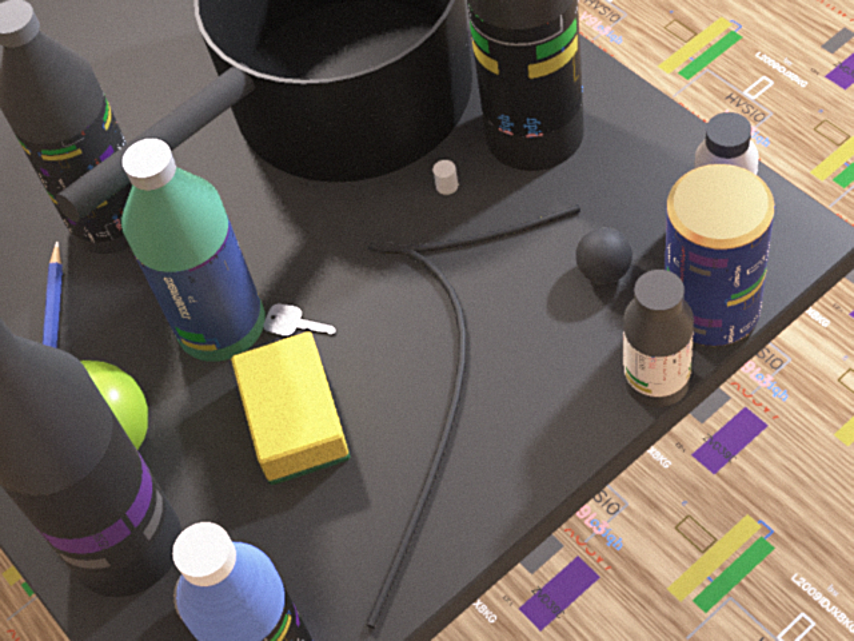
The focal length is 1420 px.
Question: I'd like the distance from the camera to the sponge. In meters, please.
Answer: 0.943 m

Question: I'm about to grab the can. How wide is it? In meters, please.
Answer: 0.063 m

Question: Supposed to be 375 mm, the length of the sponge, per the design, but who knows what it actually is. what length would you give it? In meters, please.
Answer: 0.092 m

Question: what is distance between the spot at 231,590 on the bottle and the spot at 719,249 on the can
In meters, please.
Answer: 0.361 m

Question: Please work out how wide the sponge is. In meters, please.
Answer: 0.056 m

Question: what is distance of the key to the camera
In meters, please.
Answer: 1.021 m

